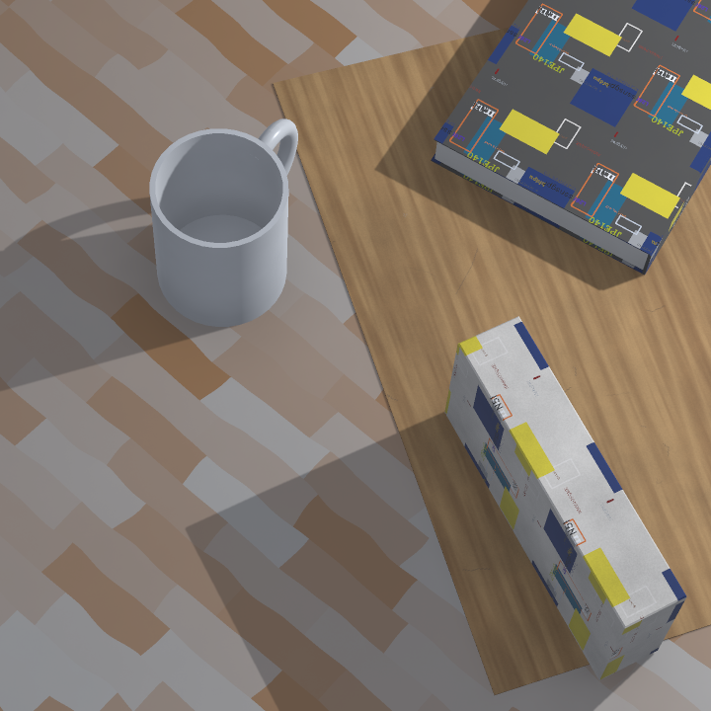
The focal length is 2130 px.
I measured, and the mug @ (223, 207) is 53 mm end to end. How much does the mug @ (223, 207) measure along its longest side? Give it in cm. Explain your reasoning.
Real size = 5.3 cm (as stated)
So the length is 5.3 cm.
